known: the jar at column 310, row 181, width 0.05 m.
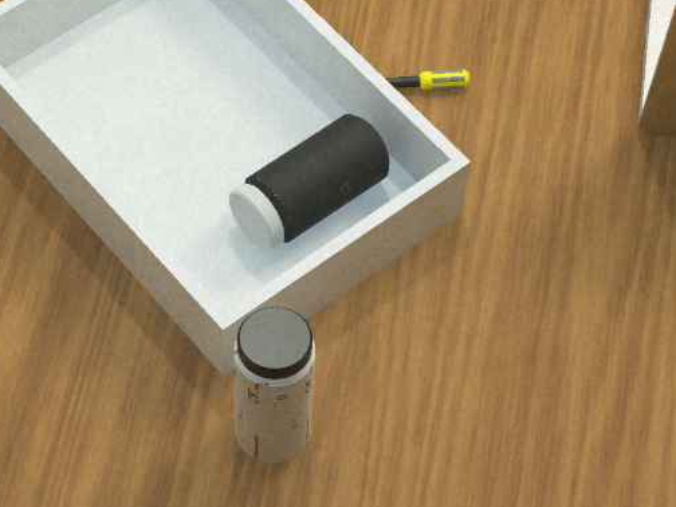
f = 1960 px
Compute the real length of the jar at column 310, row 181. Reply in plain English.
0.11 m.

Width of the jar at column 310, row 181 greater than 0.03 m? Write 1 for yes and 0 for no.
1

